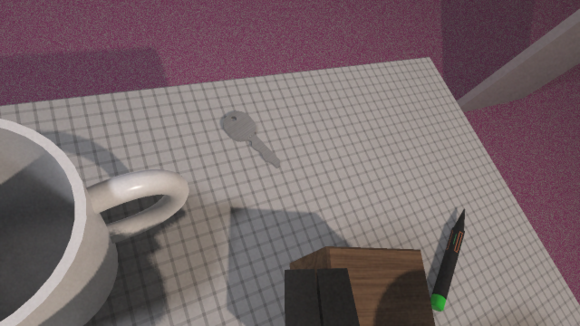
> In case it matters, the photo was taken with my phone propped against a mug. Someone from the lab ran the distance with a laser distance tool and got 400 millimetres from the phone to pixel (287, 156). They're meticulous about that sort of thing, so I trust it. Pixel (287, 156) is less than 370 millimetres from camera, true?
No.
